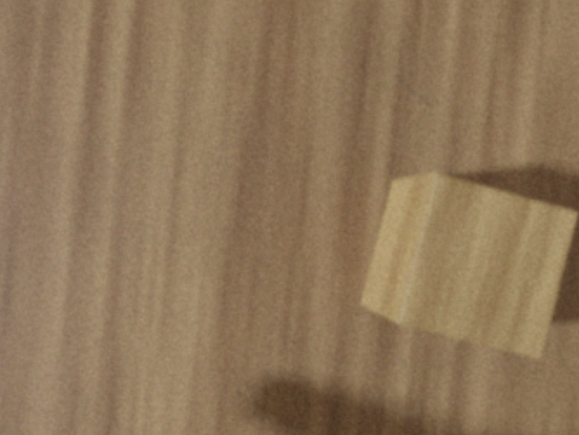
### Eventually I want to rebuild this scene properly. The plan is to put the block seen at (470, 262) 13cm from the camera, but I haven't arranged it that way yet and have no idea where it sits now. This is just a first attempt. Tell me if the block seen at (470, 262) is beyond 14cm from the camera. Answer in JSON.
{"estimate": false}

